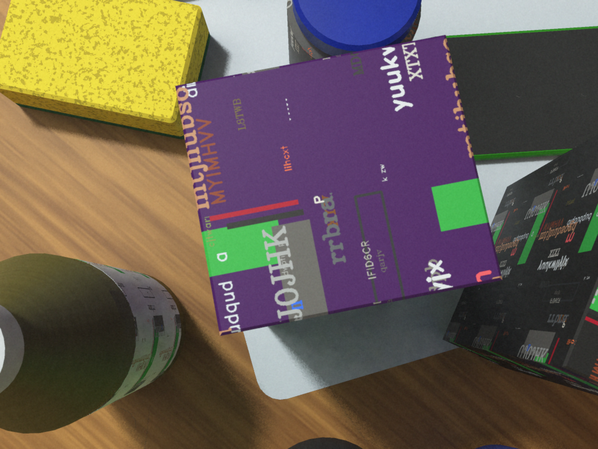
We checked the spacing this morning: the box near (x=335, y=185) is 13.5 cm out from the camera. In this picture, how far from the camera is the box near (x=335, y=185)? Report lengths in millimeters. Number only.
135
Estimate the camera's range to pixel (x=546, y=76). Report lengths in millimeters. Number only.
287
